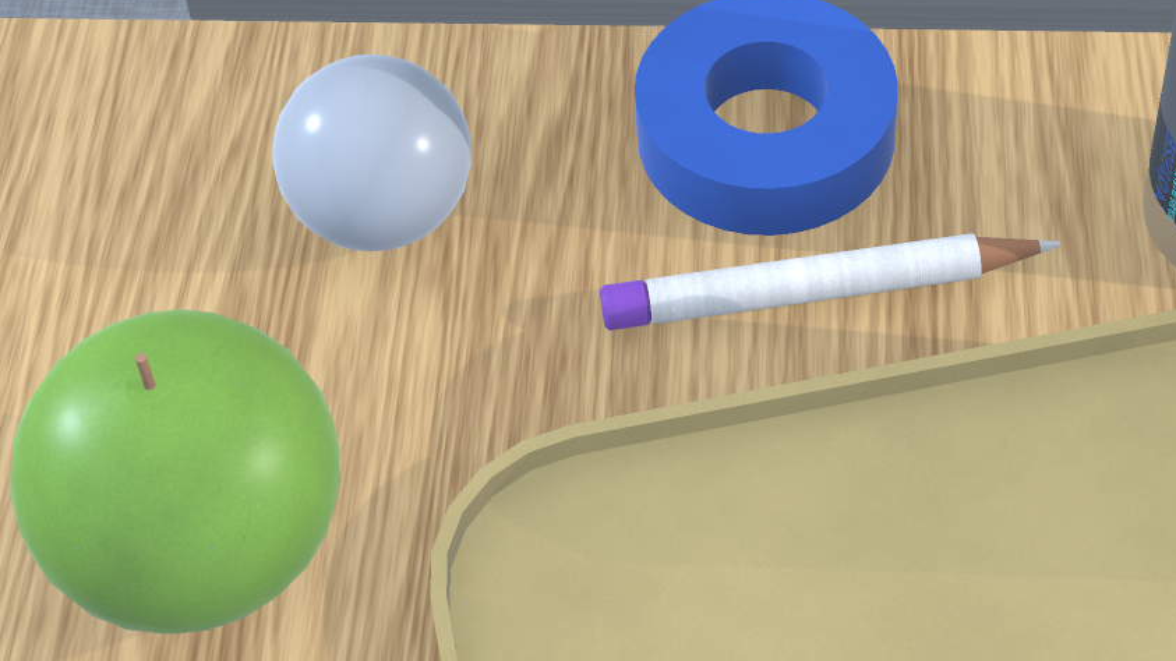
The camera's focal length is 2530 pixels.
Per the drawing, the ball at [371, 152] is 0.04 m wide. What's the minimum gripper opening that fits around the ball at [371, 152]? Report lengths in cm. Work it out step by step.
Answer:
Real size = 4.0 cm (as stated)
There's nothing to calculate: the width is 4.0 cm.
